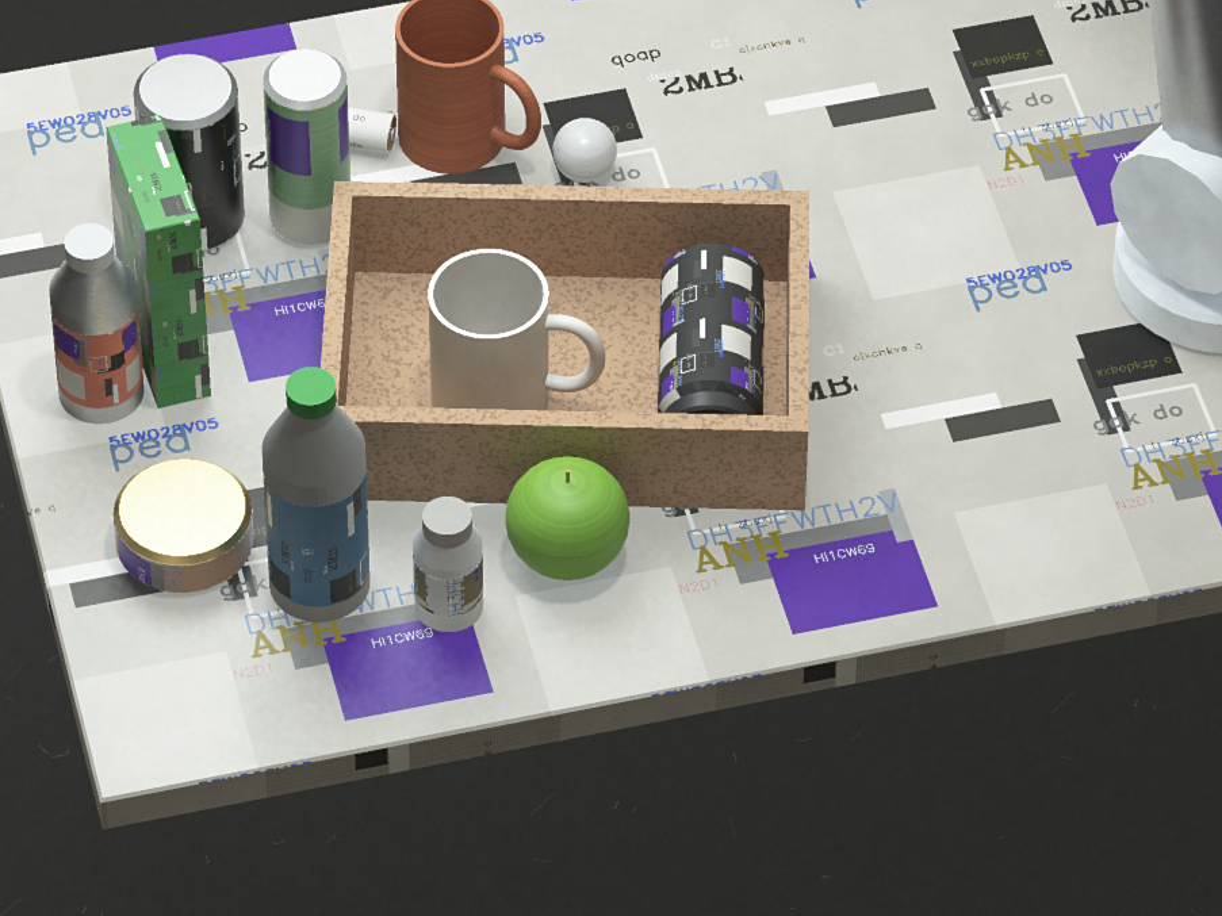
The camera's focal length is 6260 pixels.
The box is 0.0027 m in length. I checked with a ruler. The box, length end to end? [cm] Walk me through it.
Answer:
0.0027 m can't be right, so I'll go by the picture.
Depth ~ 389.1 cm
Opposite edges: (148, 119), (171, 404)
Apparent size = sqrt((171 - 148)**2 + (404 - 119)**2) = 286 px
True size = depth * apparent size / focal length = 389.1 * 286 / 6260 = 17.8 cm
